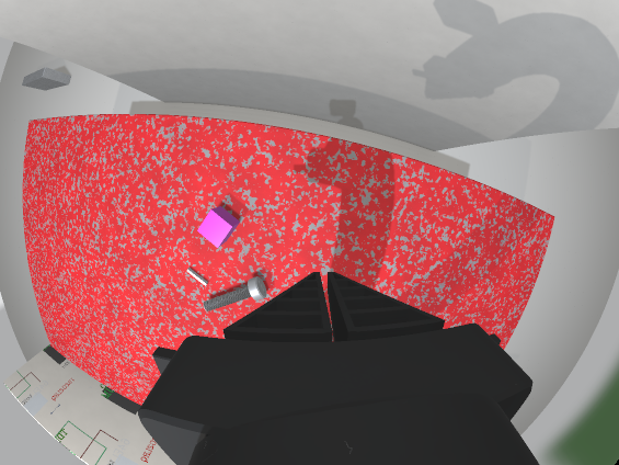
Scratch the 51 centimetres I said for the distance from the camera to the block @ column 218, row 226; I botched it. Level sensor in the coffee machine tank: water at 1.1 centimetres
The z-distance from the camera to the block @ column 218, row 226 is 33.9 centimetres.
